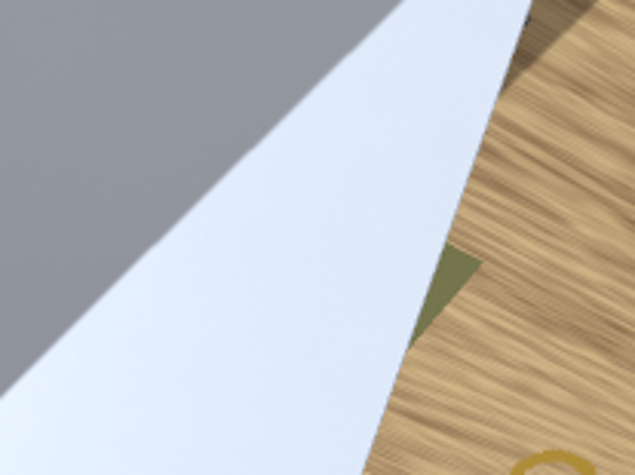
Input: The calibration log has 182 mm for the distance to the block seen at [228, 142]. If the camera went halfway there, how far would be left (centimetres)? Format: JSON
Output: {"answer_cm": 9.1}
